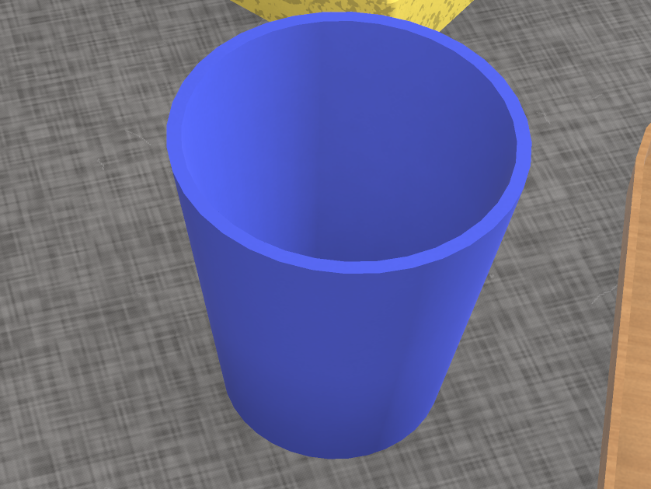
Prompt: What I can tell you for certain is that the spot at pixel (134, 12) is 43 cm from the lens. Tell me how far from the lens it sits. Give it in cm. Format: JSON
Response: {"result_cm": 43}

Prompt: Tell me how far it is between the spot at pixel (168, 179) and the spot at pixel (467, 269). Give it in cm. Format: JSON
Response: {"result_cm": 11.5}

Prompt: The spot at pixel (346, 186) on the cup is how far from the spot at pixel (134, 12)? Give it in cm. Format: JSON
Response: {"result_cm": 10.6}

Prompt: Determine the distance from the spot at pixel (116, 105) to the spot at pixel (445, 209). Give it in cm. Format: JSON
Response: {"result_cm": 10.4}

